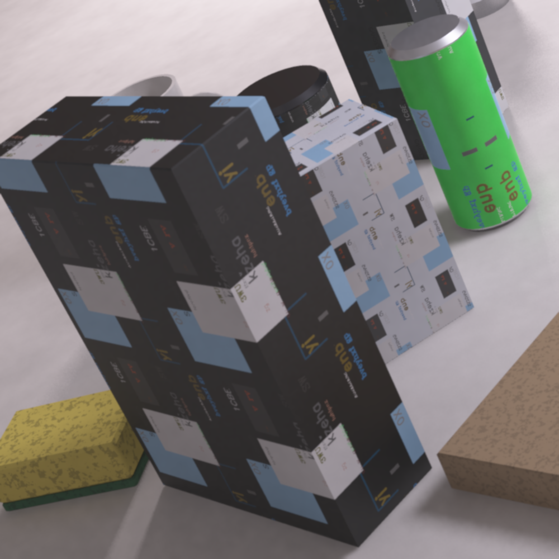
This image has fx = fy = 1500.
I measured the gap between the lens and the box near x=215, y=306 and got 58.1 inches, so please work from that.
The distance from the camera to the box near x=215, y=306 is 58.1 inches.
